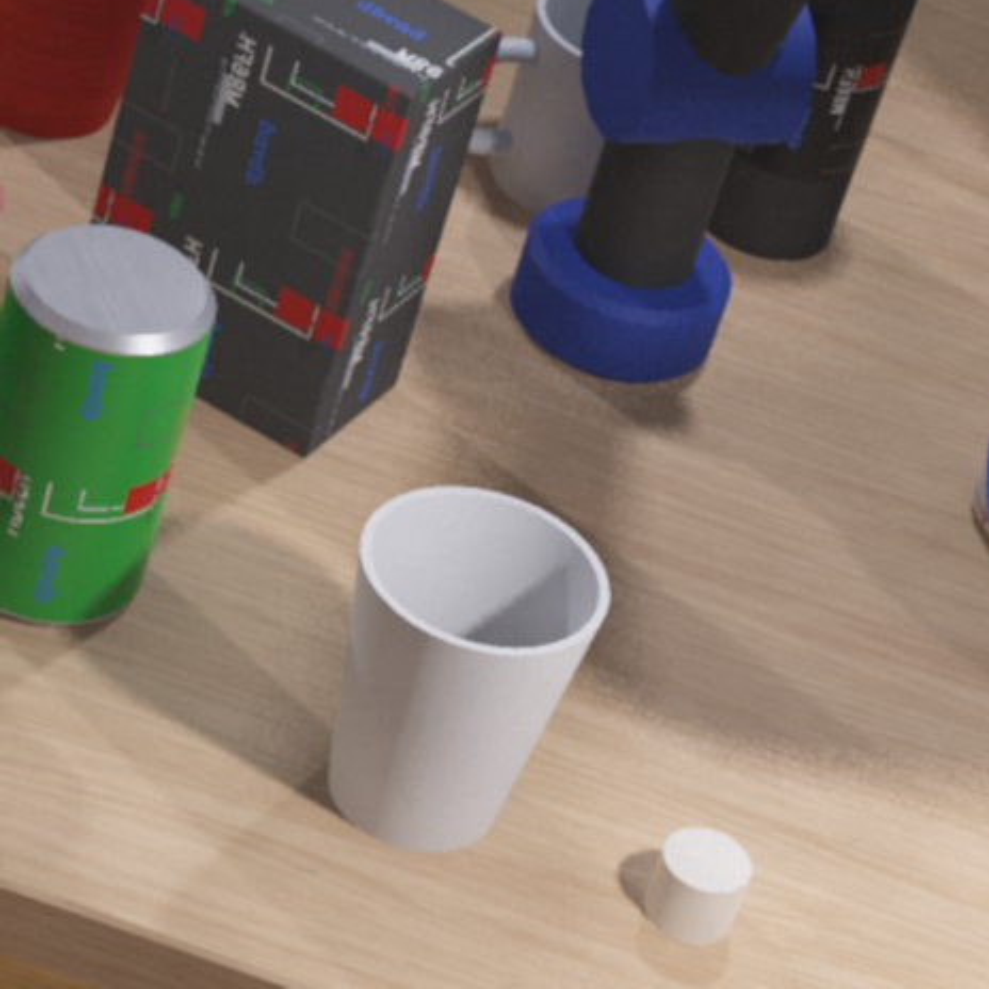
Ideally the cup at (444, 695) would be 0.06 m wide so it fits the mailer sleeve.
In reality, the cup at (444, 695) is 0.07 m wide.
